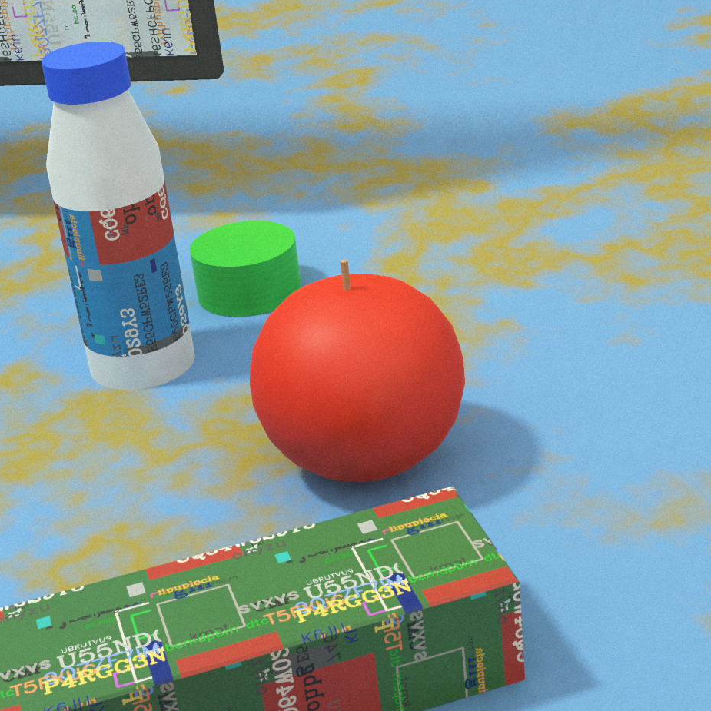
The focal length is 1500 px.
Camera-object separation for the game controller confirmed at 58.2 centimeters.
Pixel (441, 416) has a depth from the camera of 48.7 centimeters.
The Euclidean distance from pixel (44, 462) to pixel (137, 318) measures 6.5 centimeters.
